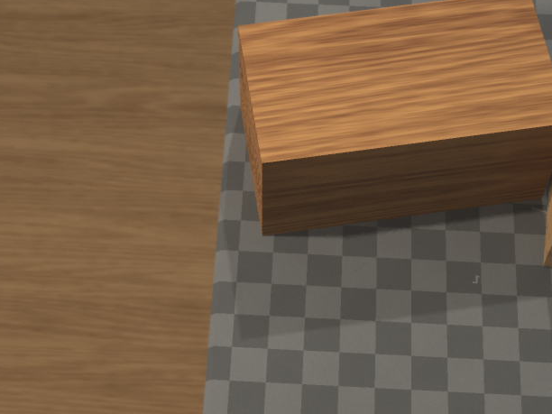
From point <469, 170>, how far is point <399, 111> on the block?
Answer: Straight line: 3.4 centimetres.
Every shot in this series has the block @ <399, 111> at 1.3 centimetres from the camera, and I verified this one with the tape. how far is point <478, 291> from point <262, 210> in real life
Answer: That's roughly 7.6 centimetres.
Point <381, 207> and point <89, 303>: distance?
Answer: Just about 102.3 centimetres.
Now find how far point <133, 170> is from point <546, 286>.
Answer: ~110.4 centimetres
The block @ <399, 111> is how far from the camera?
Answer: 1.3 centimetres can't be right. It looks like about 41.8 centimetres.
